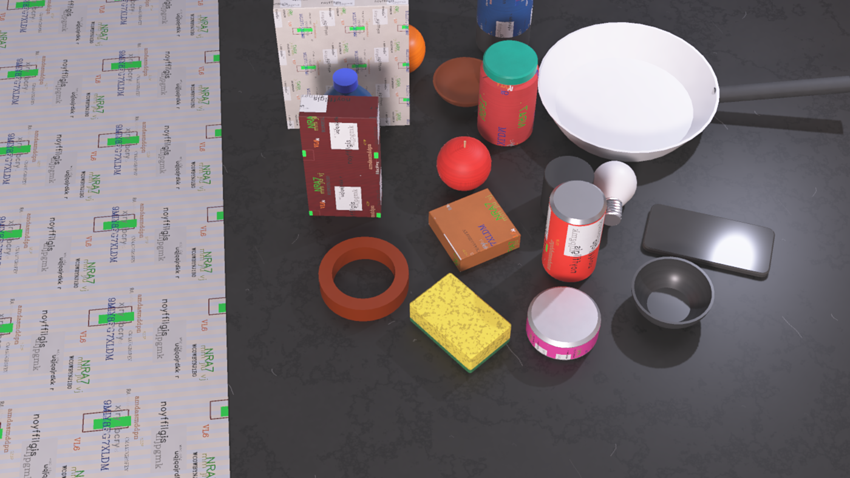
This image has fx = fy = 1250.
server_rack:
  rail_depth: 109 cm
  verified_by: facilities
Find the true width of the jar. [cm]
~7 cm
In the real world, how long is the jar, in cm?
~14 cm
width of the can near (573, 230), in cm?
~6 cm
